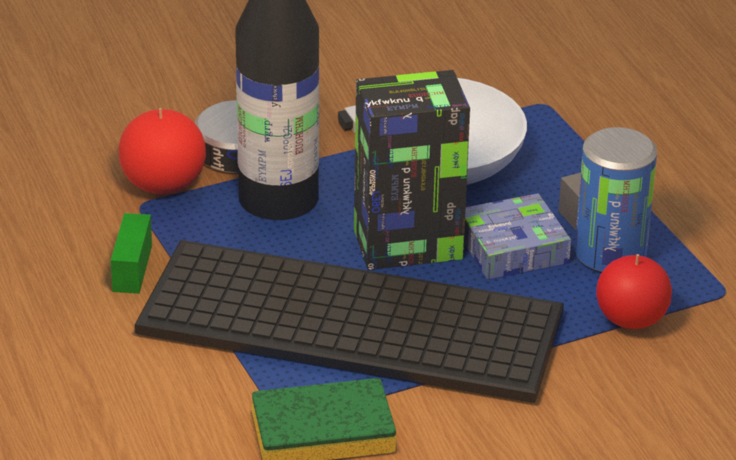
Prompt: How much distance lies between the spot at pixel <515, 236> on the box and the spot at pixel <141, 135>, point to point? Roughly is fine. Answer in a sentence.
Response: I get 36 cm.

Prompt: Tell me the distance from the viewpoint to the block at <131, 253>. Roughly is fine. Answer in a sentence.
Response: The depth is 216 cm.

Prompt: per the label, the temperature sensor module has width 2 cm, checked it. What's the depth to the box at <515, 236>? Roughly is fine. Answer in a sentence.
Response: I'd say 220 cm.

